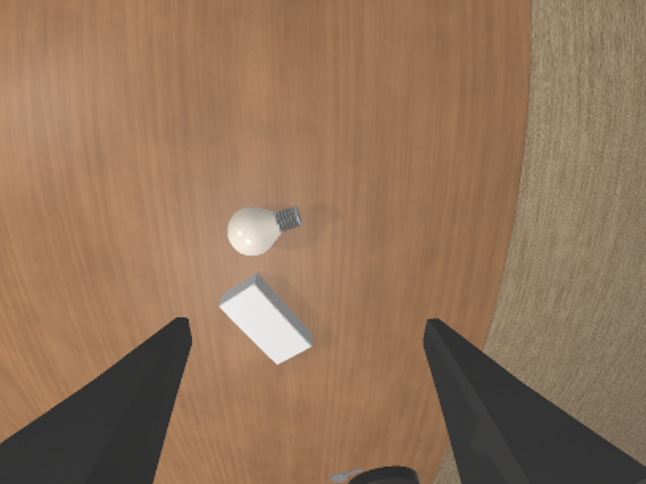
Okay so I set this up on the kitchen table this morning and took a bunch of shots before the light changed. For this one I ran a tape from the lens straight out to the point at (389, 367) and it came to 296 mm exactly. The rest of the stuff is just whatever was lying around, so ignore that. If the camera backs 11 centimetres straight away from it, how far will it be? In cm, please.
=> 40.6 centimetres
